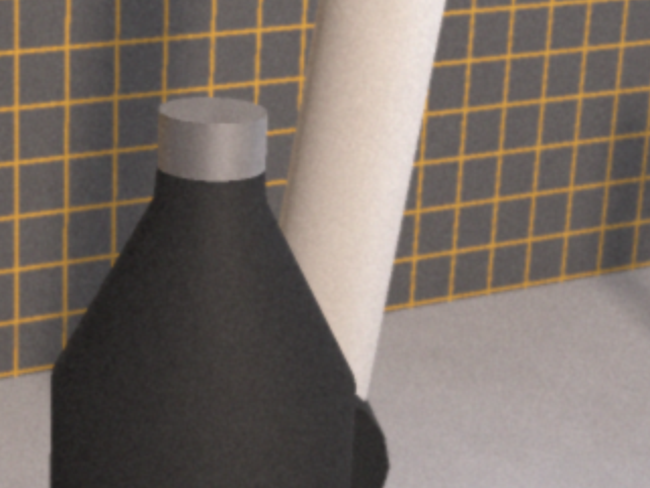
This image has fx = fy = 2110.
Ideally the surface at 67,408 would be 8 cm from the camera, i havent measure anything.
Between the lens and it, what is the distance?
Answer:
58 cm
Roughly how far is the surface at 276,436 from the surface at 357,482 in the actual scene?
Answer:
33 cm
